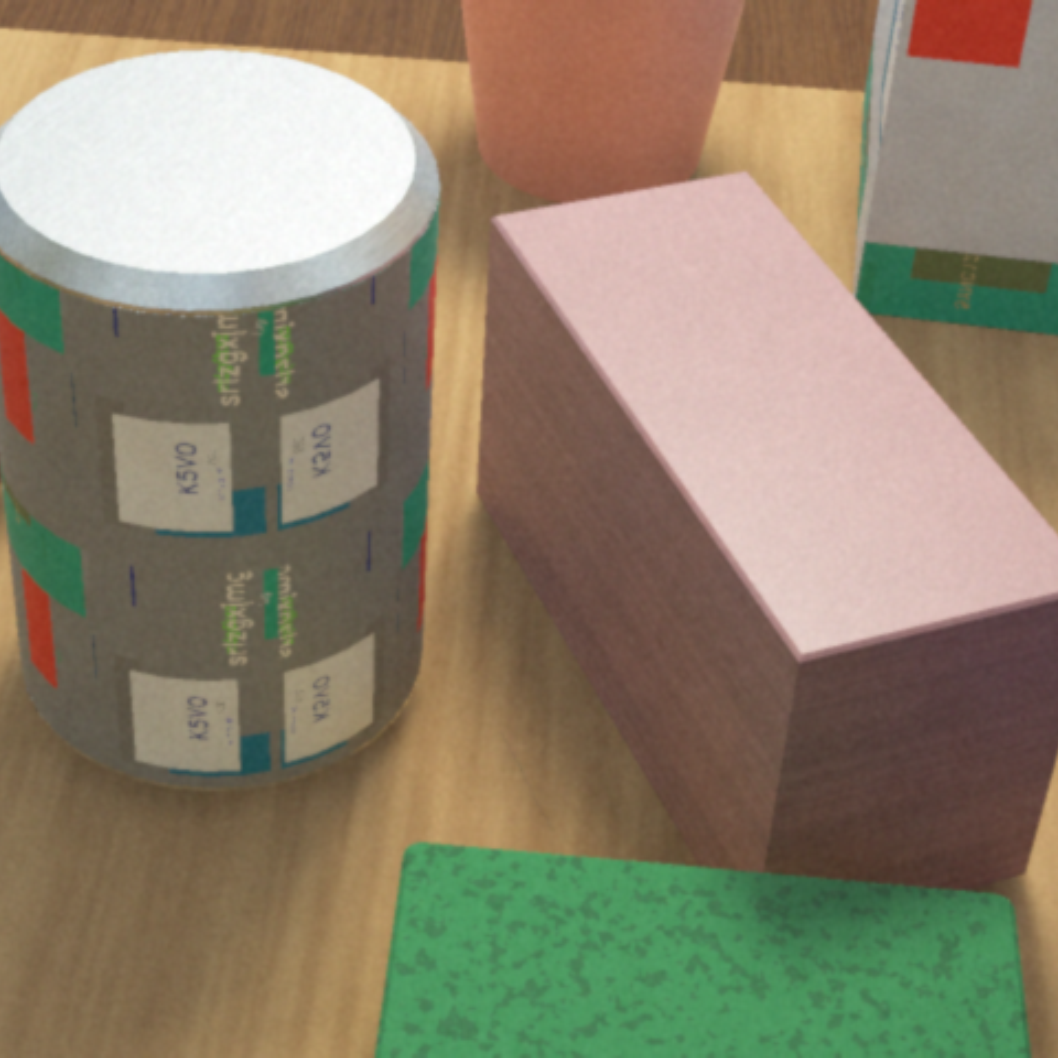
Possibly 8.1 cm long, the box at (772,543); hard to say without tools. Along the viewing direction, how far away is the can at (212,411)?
37.7 cm
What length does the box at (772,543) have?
14.4 cm
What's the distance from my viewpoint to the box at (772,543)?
38.8 cm
